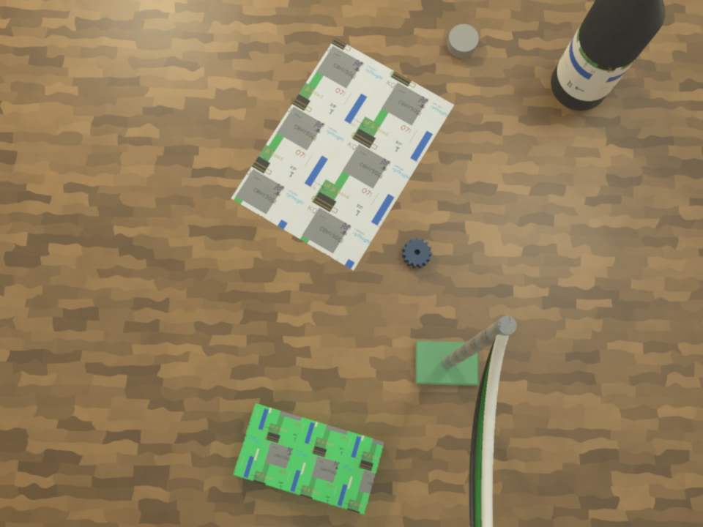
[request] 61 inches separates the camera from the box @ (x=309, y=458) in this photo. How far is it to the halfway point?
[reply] 30.5 inches
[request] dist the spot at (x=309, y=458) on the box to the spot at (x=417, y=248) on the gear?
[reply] Roughly 17.6 inches
